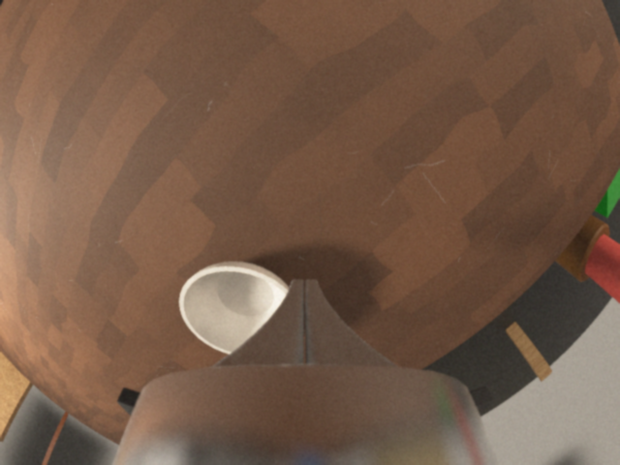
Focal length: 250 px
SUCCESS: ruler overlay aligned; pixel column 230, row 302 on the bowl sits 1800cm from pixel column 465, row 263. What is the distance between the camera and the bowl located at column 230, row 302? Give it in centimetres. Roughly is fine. I'd estimate 18cm.
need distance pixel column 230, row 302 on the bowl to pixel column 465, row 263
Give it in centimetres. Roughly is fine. That 1800cm doesn't fit this picture. I'd estimate 20cm.
